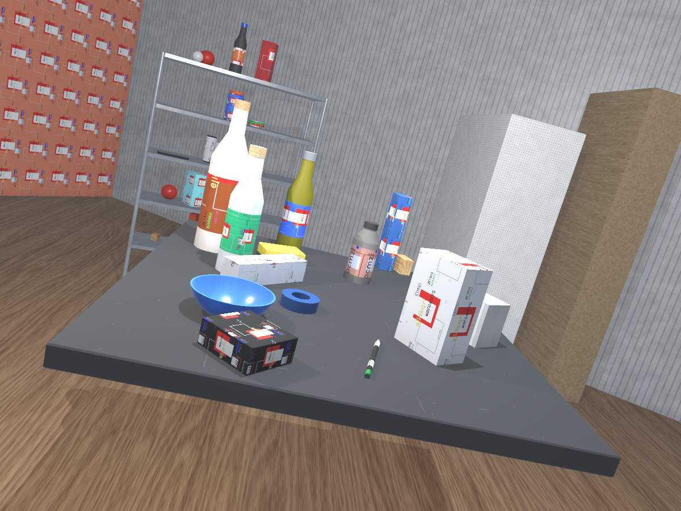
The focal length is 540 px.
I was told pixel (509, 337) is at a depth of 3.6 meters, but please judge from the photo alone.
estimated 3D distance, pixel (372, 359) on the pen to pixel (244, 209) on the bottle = 0.366 meters.
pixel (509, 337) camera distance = 2.779 meters.
